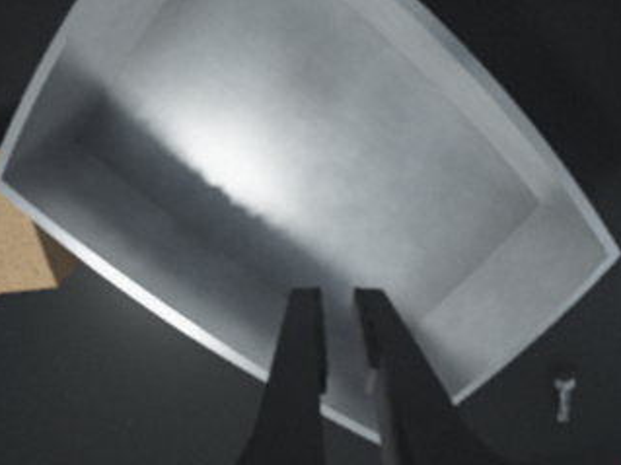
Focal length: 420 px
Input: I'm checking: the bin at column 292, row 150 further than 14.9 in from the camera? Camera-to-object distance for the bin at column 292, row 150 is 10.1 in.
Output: No
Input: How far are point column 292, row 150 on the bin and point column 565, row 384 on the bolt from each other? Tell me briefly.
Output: 12.7 in
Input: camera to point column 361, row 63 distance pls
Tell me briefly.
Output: 9.3 in from the camera.
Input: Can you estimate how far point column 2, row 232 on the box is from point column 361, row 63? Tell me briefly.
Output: 9.8 in
